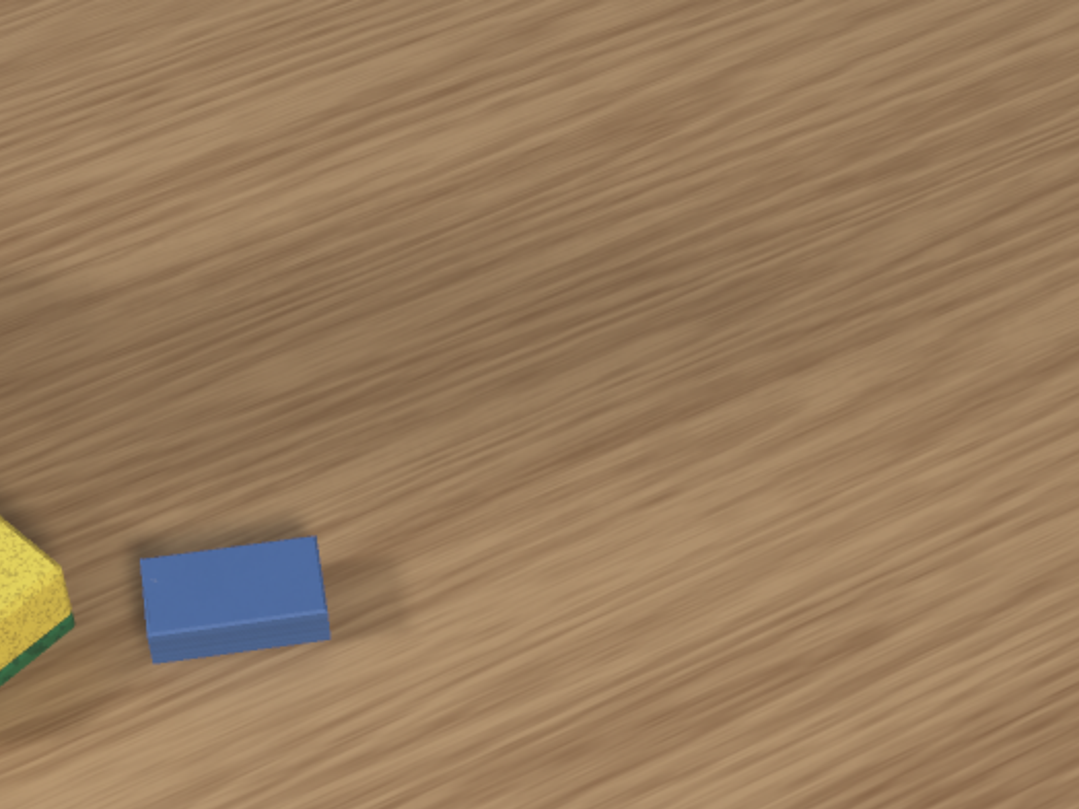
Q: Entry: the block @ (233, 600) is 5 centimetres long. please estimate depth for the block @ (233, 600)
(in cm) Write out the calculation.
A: Real span = 5.0 cm (from the question)
Opposite edges: (146, 611), (321, 588)
Span in pixels = √((321 - 146)² + (611 - 588)²) = 177 px
Focal length ≈ 2500 px
Depth = focal length × real span / span in pixels = 2500 × 5.0 / 177 = 70.6 cm
